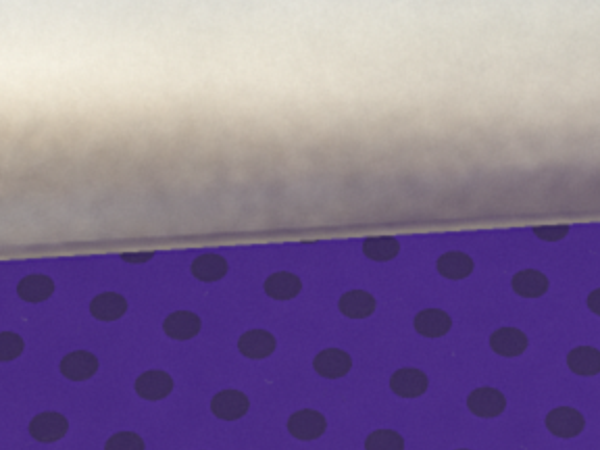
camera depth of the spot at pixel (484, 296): 168 centimetres
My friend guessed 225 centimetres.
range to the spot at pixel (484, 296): 168 centimetres
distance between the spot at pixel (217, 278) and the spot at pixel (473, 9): 137 centimetres
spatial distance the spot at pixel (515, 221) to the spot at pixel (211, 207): 6 centimetres
